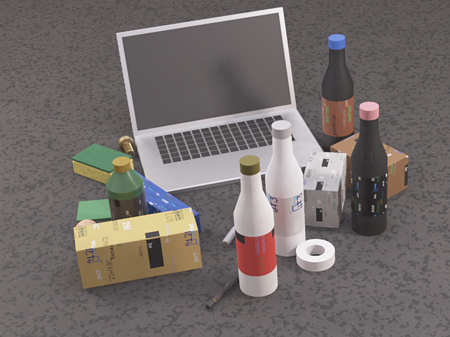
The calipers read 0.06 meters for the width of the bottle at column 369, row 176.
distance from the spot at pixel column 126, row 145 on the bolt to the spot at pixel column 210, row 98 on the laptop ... 0.21 meters.
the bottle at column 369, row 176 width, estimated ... 0.06 meters.
